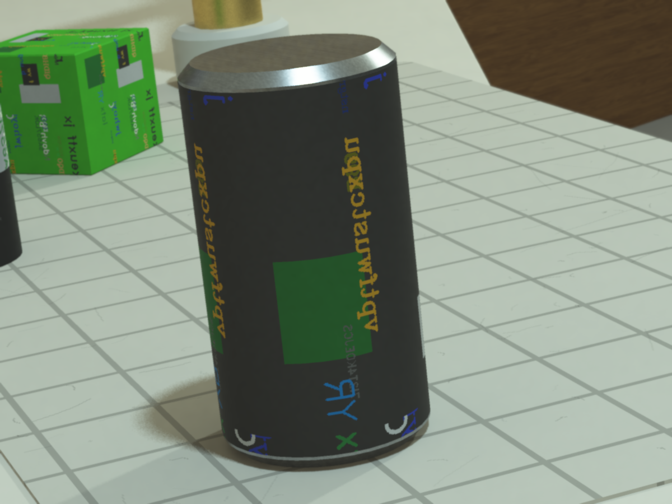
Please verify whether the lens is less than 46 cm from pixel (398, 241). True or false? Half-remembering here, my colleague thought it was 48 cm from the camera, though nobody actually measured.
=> false
